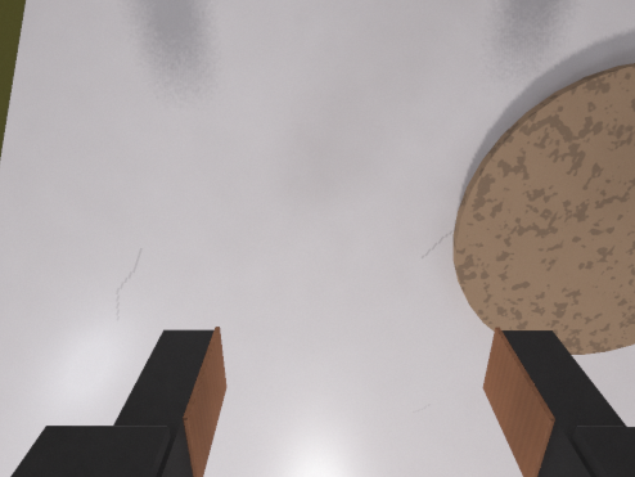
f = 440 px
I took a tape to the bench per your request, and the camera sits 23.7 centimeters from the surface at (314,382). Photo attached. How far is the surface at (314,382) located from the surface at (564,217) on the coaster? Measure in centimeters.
approximately 14.8 centimeters
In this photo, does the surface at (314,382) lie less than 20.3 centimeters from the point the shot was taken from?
nope
